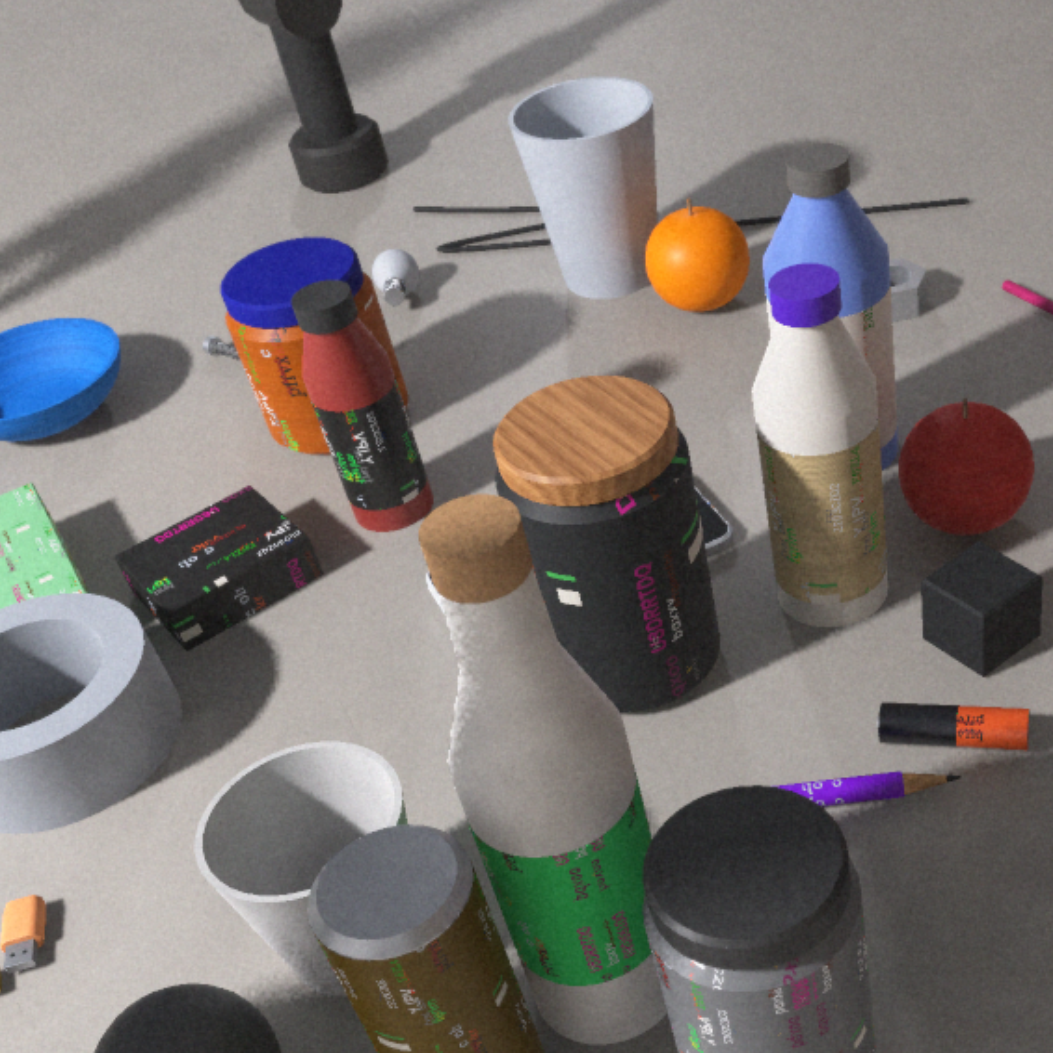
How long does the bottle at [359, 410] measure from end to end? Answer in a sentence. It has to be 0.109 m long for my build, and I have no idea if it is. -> Along its longest axis, the bottle at [359, 410] measures 0.137 m.
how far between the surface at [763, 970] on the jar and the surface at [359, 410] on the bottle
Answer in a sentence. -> In the real scene, the surface at [763, 970] on the jar and the surface at [359, 410] on the bottle are separated by 0.443 m, point to point.
